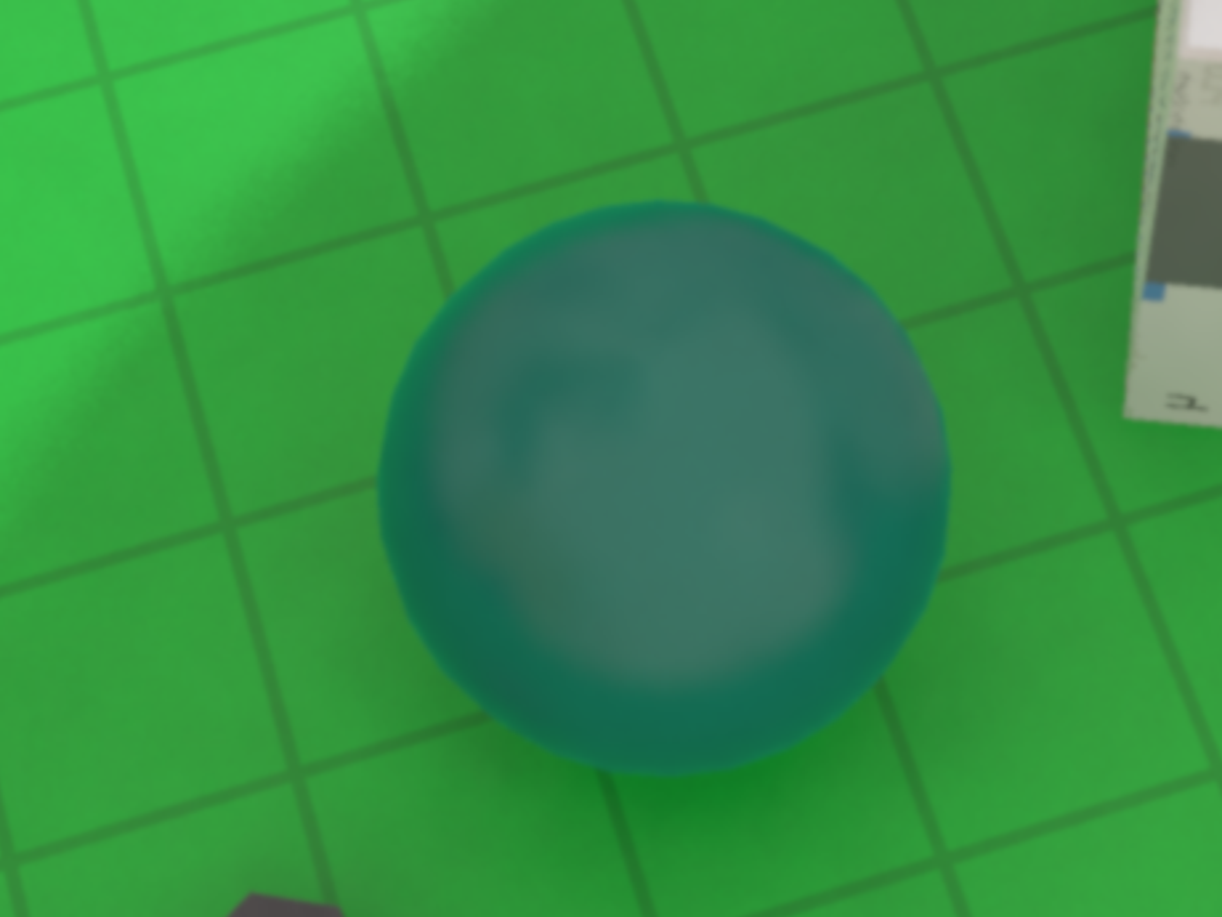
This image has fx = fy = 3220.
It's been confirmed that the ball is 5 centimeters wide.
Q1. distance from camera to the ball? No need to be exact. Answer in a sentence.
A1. That's 27 centimeters.

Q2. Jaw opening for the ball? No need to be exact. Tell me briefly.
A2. According to the information above, 5 centimeters.

